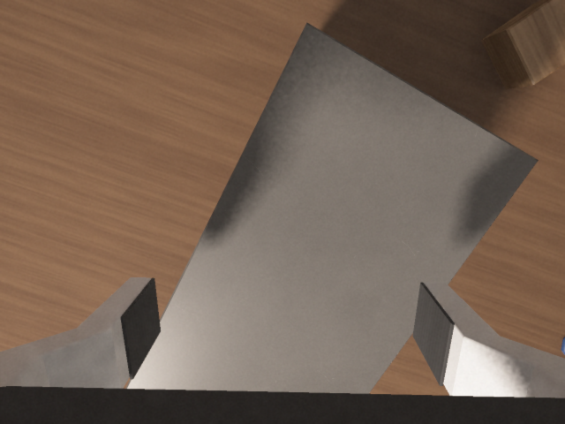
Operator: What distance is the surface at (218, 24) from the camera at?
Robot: 20.2 centimetres.
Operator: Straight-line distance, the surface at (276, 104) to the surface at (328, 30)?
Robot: 10.3 centimetres.
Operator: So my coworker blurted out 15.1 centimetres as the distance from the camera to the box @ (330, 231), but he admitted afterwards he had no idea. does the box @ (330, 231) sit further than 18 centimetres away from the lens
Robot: No.
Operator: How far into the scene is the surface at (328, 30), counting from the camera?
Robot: 20.3 centimetres.
